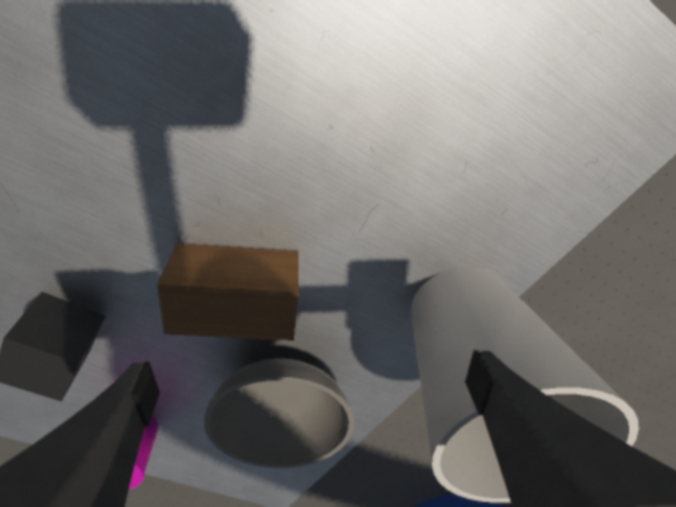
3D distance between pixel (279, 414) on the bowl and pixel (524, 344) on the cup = 17.2 cm
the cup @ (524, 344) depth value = 16.6 cm
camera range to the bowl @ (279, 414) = 27.5 cm
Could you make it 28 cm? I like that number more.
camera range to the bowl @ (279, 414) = 27.5 cm
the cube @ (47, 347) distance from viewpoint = 19.1 cm
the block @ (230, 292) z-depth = 17.6 cm
